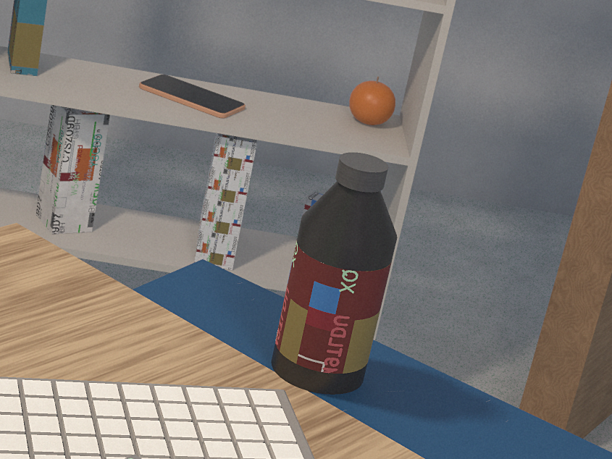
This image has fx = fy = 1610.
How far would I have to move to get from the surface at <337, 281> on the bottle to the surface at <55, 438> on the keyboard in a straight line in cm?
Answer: around 20.2 centimetres
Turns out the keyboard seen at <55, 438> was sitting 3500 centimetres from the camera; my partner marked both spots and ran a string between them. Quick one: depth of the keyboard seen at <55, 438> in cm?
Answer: Roughly 86 centimetres. The 3500 centimetres figure must have the wrong number or unit.
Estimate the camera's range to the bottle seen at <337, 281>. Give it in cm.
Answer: around 96.4 centimetres
